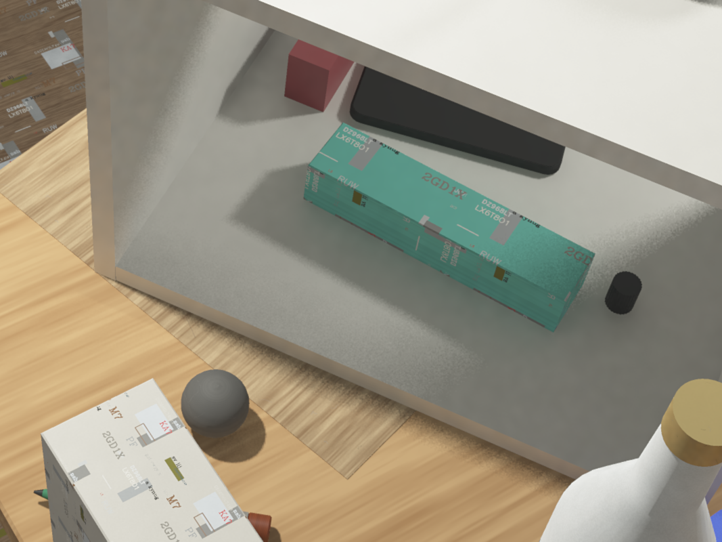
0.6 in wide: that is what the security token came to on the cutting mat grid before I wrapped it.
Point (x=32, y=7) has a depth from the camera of 92 in.
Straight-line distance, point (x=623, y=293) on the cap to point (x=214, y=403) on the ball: 10 in.
